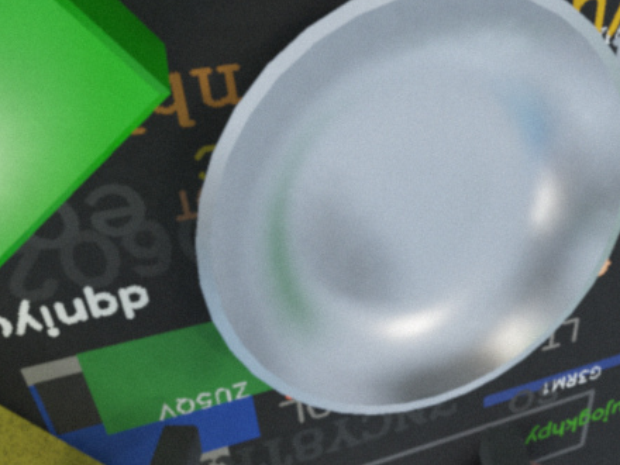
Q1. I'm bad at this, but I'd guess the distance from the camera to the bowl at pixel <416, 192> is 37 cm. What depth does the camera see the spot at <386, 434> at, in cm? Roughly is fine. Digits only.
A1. 19

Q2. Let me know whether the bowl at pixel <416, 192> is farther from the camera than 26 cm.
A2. No

